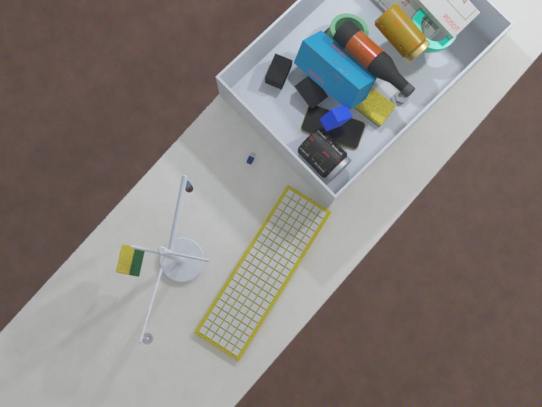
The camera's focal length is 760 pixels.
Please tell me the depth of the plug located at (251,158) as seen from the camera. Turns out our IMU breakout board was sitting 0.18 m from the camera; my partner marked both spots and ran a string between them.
1.93 m

